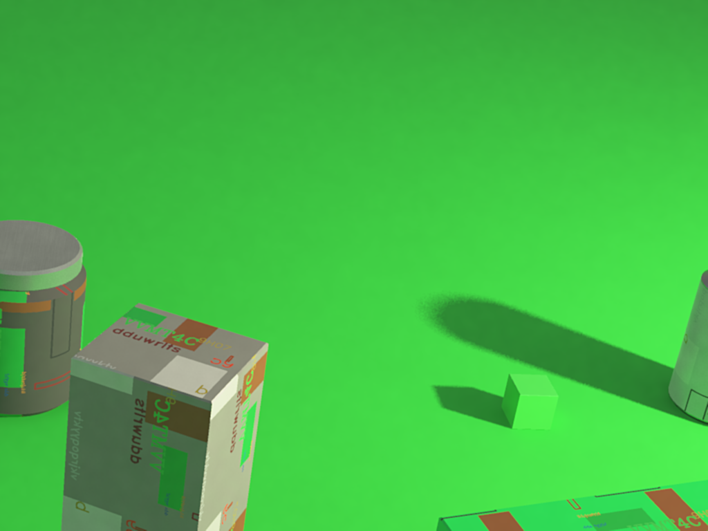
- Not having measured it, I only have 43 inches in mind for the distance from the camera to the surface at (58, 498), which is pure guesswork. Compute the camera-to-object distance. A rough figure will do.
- 32 inches
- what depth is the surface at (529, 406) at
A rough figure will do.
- 38 inches
